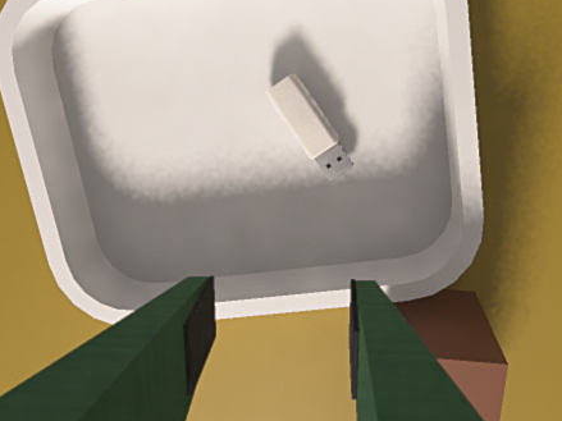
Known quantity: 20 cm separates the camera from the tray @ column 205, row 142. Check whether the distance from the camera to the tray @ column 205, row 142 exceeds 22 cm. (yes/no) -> no
